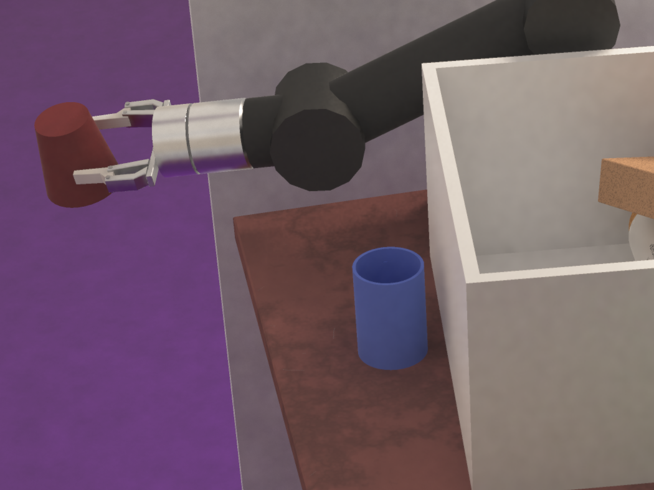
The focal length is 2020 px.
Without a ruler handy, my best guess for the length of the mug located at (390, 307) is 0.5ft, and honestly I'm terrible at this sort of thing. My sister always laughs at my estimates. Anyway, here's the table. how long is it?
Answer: About 0.4ft
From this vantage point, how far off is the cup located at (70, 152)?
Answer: About 6.7ft
